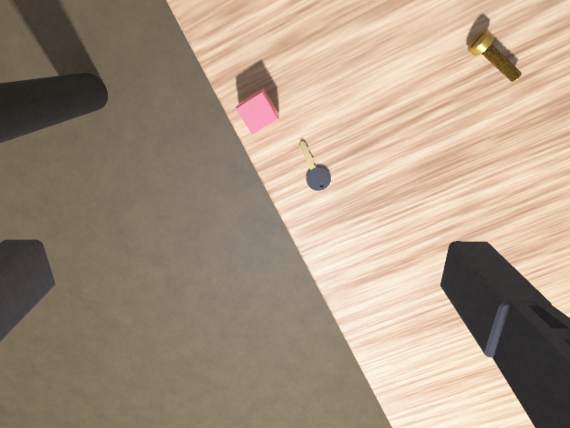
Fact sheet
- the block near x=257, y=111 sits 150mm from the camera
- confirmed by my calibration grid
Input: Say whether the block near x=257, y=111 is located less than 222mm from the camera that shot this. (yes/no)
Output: Yes
